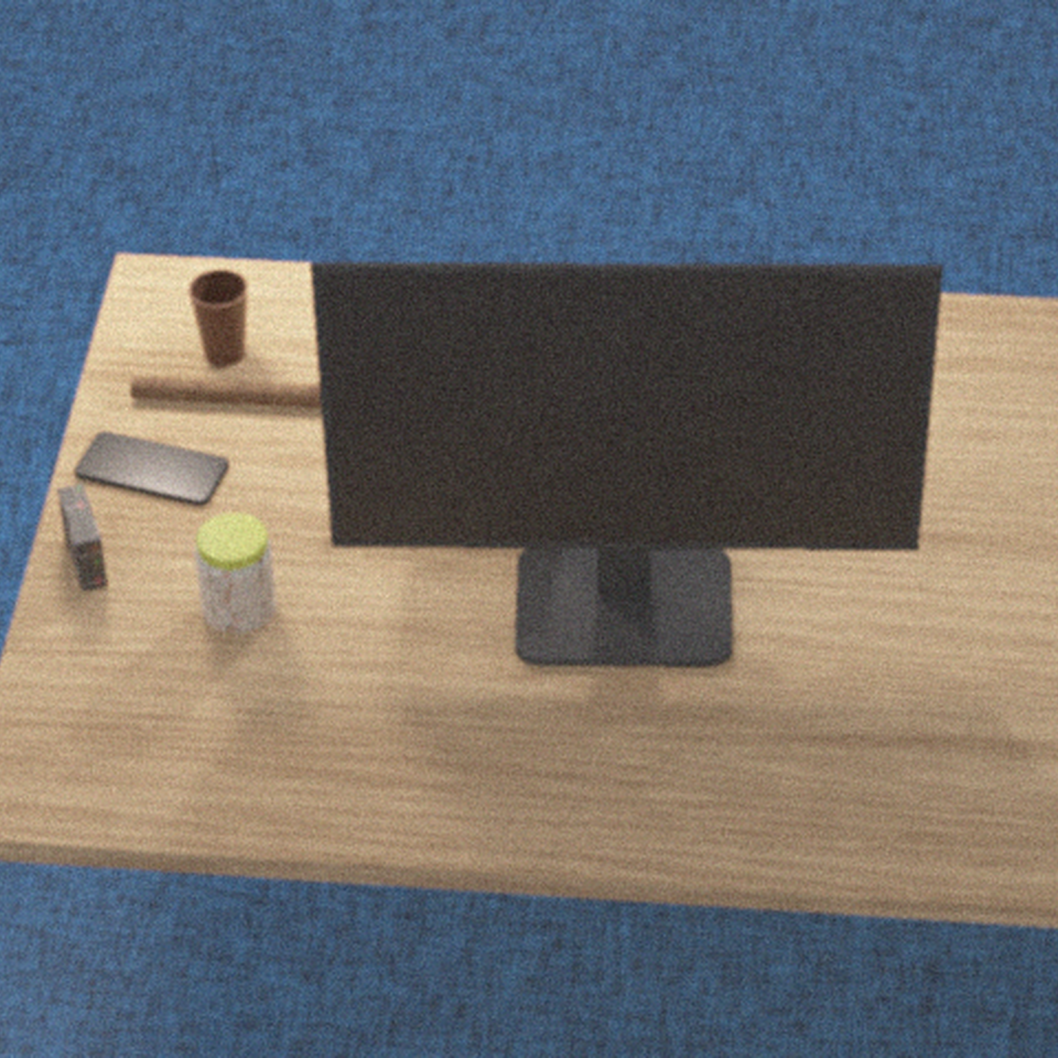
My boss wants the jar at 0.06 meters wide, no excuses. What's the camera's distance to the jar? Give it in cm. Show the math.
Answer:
True size ~ 7.2 cm
Edge pixels: (199, 576), (271, 569)
Apparent size = sqrt((271 - 199)**2 + (576 - 569)**2) = 72 px
Focal length ~ 3400 px
Distance = focal length * true size / apparent size = 3400 * 7.2 / 72 = 340.0 cm
